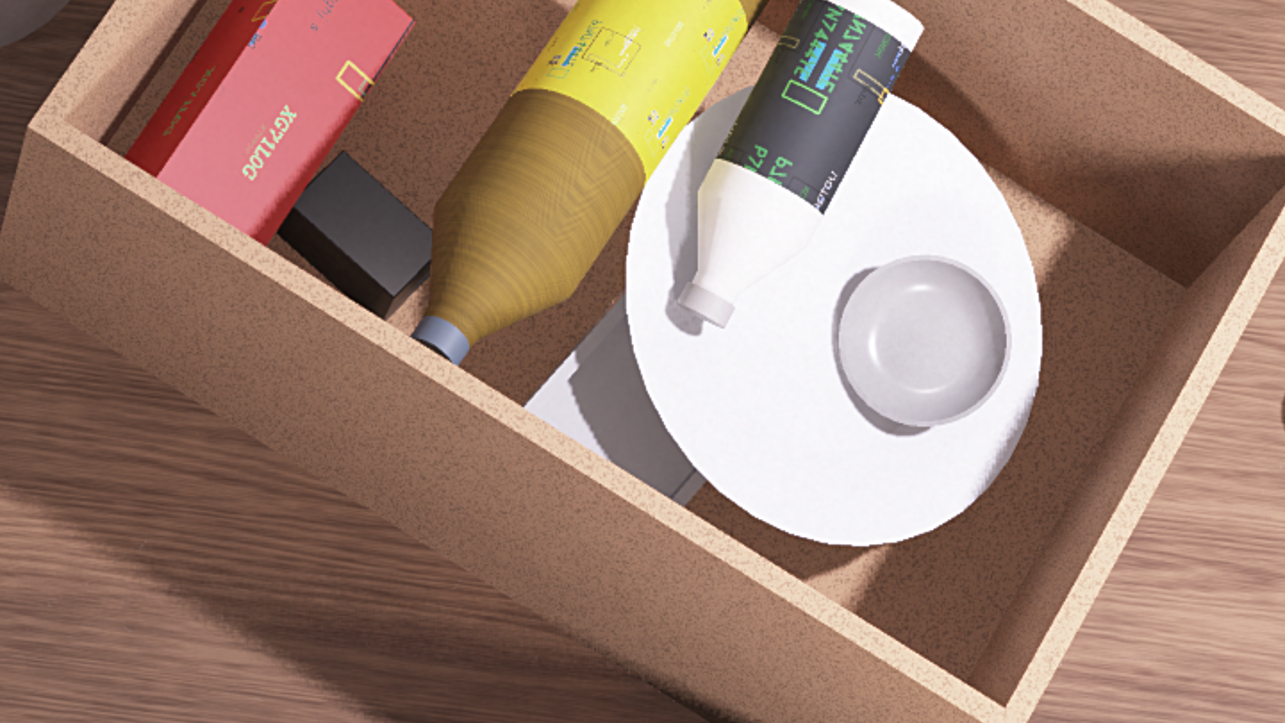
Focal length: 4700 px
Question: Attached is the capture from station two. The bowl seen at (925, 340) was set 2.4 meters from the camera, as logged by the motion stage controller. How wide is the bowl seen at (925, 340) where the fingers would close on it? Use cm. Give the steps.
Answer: Depth ~ 240.0 cm (your figure)
Endpoints: (839, 340), (1011, 340)
Size in pixels = 1011 - 839 = 172 px
True size = depth * size in pixels / focal length = 240.0 * 172 / 4700 = 8.8 cm
